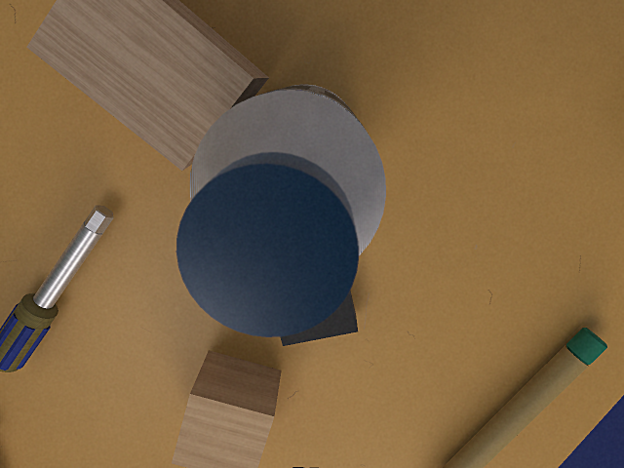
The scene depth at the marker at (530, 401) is 25.7cm.
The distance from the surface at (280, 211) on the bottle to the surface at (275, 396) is 18.1cm.
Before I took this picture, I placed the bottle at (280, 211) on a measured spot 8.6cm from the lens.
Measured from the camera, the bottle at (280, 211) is 8.6cm away.
